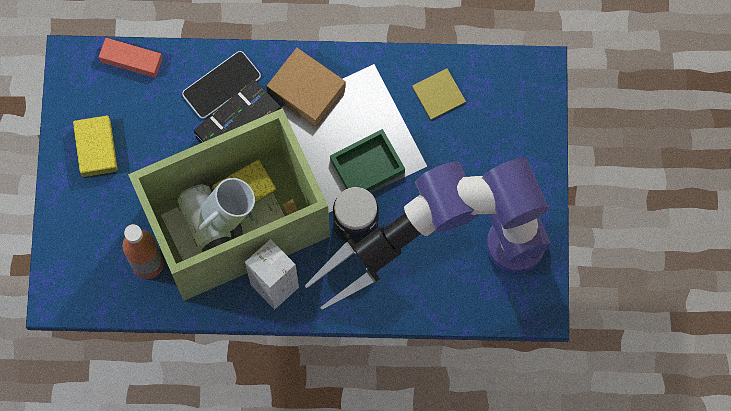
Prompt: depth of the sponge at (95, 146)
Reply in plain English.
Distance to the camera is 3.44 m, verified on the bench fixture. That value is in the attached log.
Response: The depth at the sponge at (95, 146) is 3.44 m.

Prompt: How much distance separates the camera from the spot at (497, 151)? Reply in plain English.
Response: In camera coordinates, the spot at (497, 151) has a depth of 3.48 m.

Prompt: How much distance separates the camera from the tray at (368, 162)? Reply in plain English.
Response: The depth of the tray at (368, 162) is 3.47 m.

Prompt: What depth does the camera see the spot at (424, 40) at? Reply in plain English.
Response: The camera sees the spot at (424, 40) at a depth of 4.53 m.

